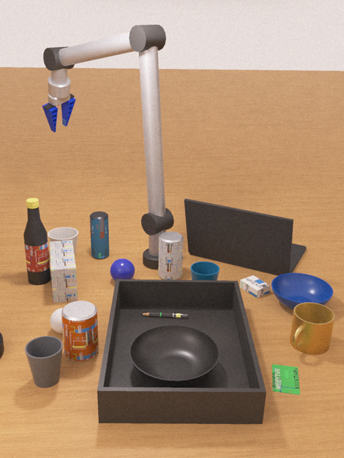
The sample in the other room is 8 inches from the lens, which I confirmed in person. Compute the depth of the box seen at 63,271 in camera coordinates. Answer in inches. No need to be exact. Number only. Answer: 52
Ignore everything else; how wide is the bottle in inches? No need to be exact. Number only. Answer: 2
